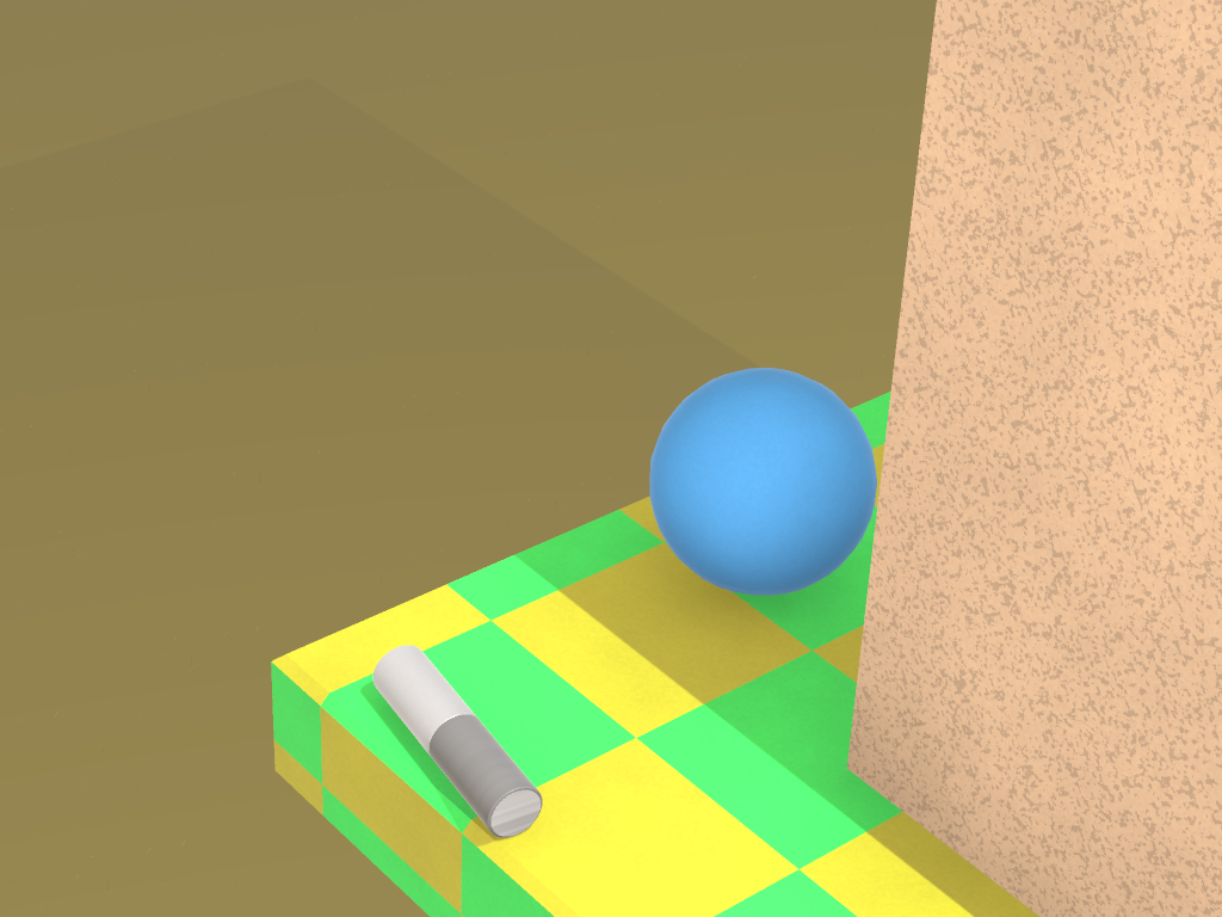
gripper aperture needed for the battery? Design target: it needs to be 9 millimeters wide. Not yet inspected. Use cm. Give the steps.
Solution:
Distance ≈ 46.1 cm
Opposite edges: (434, 759), (480, 722)
Apparent size = sqrt((480 - 434)^2 + (759 - 722)^2) = 59 px
Focal length ≈ 2700 px
Physical size = distance * apparent size / focal length = 46.1 * 59 / 2700 = 1.0 cm
